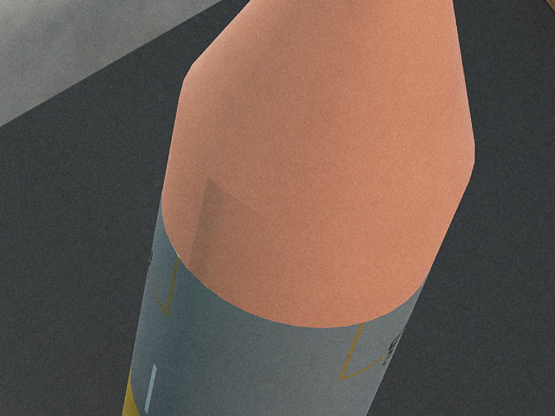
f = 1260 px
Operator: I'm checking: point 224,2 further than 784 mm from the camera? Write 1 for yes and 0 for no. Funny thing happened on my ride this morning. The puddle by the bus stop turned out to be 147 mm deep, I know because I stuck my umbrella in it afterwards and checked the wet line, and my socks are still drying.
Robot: 0.
